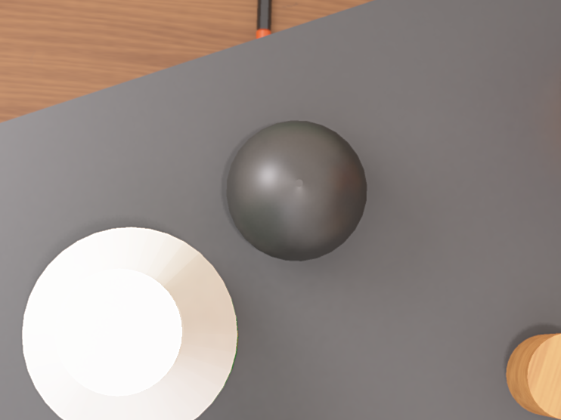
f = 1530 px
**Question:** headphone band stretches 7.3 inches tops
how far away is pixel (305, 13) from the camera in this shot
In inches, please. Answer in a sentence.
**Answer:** Seen from the camera, pixel (305, 13) lies at a depth of 33.6 inches.

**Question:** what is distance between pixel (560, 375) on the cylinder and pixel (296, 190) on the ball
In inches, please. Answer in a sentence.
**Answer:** A straight line from pixel (560, 375) on the cylinder to pixel (296, 190) on the ball would be 3.7 inches long.

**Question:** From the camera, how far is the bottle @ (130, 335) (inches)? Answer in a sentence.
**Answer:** The depth of the bottle @ (130, 335) is 14.3 inches.

